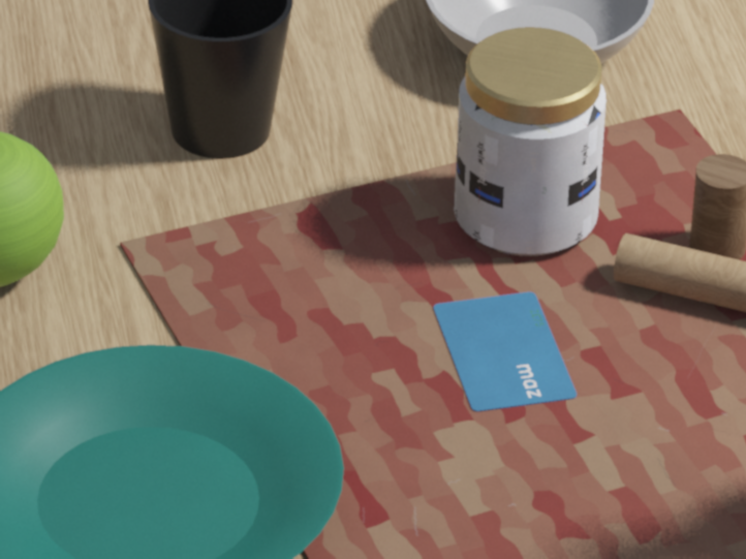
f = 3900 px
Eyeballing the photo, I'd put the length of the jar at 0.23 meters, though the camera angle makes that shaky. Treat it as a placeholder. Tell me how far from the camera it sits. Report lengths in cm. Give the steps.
Physical size ≈ 11.8 cm
Edges: (525, 255), (535, 27)
Size in the image = √((535 − 525)² + (255 − 27)²) = 228 px
Distance from the camera = focal length × physical size ÷ size in the image = 3900 × 11.8 ÷ 228 = 201.8 cm
